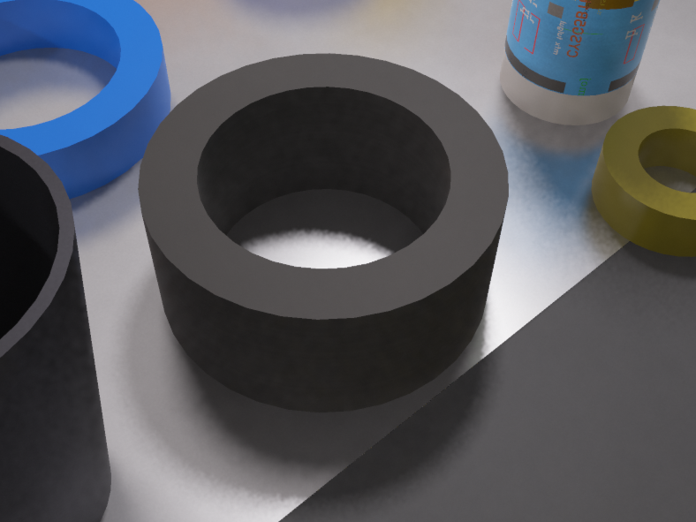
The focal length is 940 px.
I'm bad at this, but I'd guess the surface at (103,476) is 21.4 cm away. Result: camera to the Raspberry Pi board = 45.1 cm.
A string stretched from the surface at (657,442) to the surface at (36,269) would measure 18.3 cm.
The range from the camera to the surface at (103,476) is 25.3 cm.
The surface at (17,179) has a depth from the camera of 20.9 cm.
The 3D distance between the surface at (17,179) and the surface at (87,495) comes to 8.5 cm.
